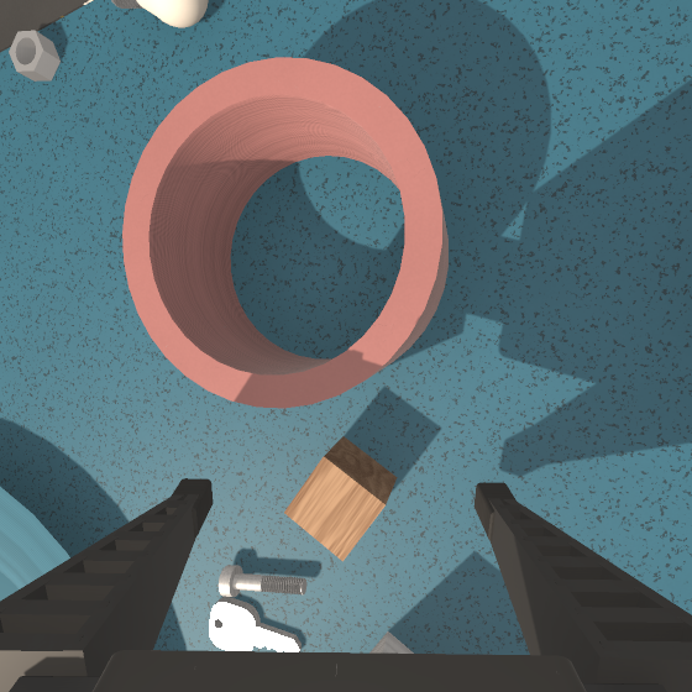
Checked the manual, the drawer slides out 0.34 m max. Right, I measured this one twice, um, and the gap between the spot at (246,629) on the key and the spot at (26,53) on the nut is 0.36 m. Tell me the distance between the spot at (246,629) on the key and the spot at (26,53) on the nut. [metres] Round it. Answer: 0.36
